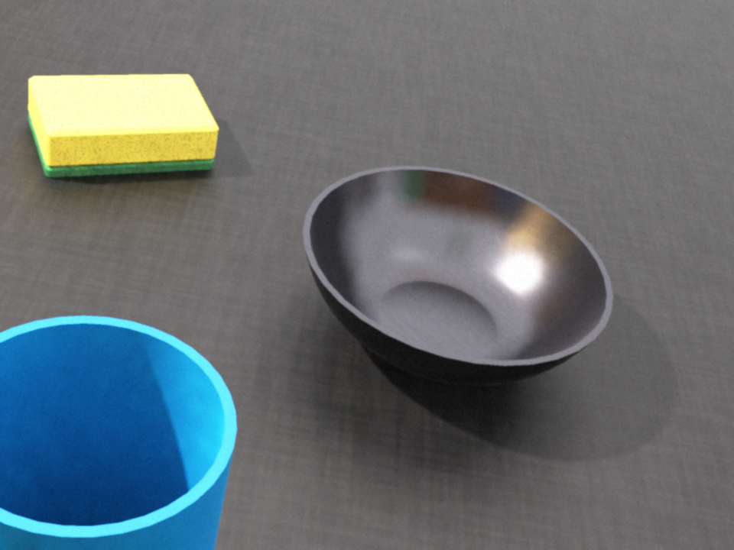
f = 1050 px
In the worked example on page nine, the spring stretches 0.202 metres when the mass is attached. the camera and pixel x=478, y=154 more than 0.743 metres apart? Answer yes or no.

no

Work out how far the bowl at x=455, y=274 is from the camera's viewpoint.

0.532 metres

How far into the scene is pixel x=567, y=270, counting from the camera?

0.51 metres

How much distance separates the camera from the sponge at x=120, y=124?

0.535 metres

